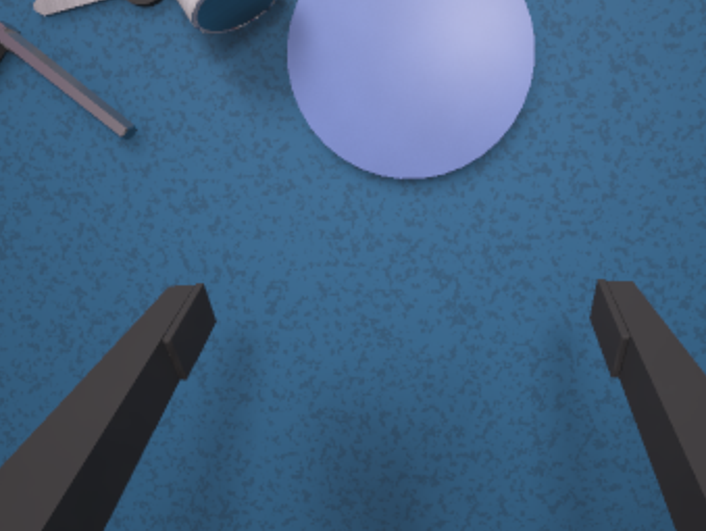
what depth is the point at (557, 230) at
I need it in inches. 7
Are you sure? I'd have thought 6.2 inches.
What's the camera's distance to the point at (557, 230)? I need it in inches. 7
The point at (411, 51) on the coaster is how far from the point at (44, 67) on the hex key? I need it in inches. 5.2
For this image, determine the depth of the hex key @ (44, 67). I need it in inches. 7.8
